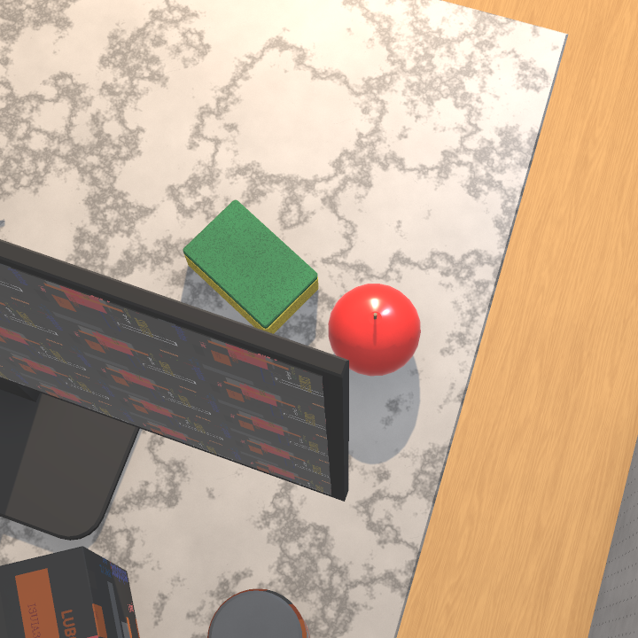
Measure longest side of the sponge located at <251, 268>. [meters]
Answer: around 0.097 m
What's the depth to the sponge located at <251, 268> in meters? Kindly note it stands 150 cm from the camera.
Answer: 1.5 m
